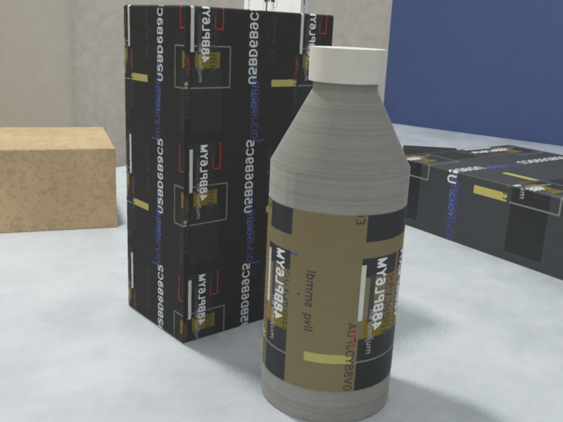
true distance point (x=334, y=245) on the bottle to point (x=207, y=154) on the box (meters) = 0.096
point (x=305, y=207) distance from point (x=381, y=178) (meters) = 0.031
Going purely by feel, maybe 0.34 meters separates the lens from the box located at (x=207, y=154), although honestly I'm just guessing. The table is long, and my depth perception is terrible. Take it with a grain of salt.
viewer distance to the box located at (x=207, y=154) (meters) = 0.322
